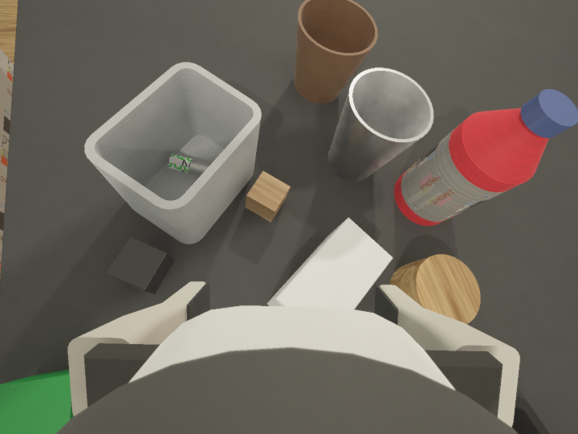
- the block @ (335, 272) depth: 22 cm
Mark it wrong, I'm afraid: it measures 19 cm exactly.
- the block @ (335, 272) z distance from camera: 19 cm
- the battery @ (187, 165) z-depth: 24 cm
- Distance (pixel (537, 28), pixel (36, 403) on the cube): 67 cm
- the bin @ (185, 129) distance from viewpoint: 24 cm
